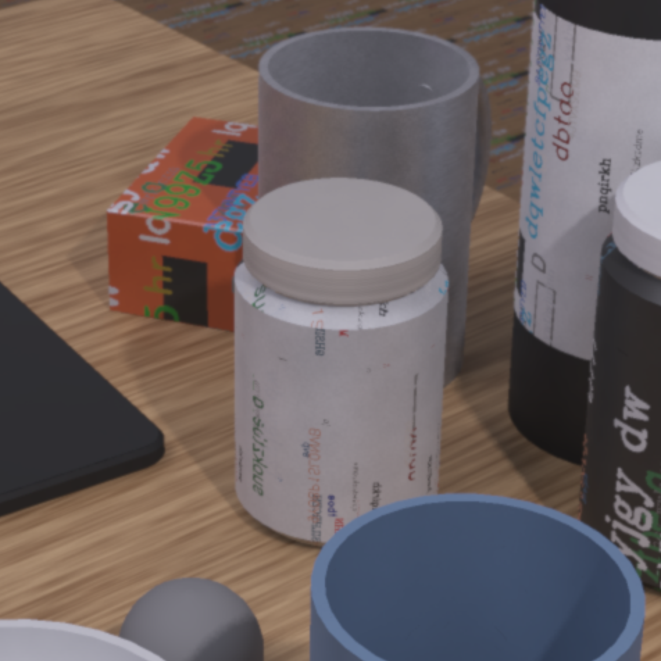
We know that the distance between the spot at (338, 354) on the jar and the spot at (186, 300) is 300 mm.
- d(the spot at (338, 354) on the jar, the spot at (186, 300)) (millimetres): 300
